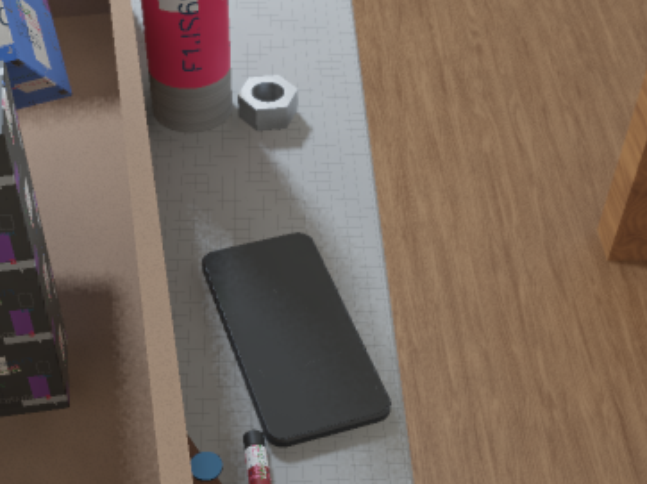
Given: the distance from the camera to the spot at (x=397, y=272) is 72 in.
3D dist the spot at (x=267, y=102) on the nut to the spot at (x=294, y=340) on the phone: 8.4 in.
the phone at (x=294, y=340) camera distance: 25 in.
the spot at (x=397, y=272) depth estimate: 72 in.
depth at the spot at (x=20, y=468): 22.5 in.
